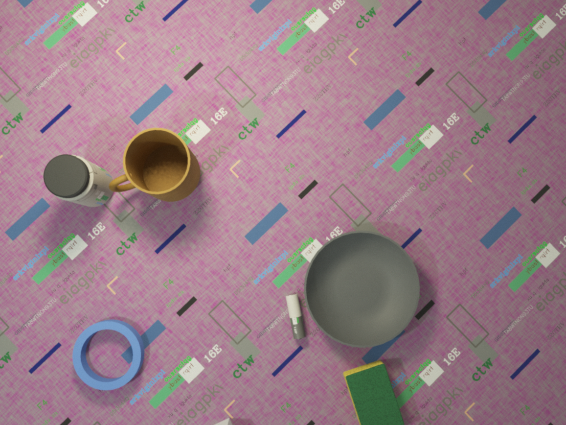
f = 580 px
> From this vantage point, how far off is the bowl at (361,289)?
Around 0.879 m.
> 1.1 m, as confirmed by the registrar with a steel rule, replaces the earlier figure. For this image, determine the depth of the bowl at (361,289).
The stated value is 1.1 m.
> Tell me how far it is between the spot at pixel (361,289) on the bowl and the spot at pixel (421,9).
It comes to 0.563 m.
